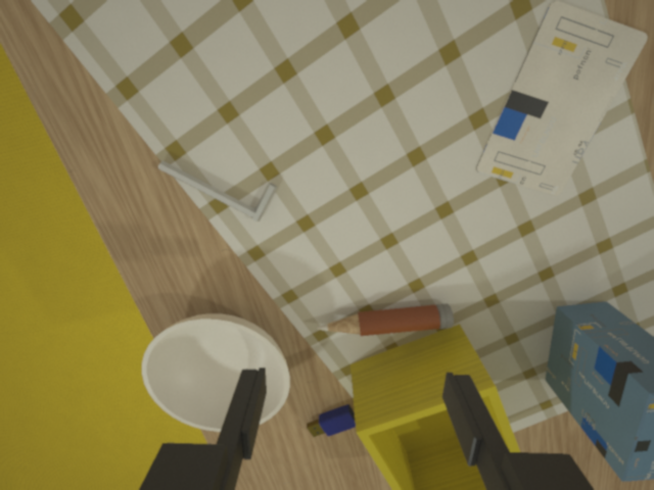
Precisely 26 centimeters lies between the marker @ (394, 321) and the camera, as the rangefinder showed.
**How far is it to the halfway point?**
13 centimeters.

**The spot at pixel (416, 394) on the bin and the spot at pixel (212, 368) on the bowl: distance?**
16.4 centimeters.

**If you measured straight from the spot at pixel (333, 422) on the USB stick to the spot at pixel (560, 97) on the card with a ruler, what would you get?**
29.4 centimeters.

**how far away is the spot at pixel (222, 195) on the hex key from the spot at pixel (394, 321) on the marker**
15.1 centimeters.

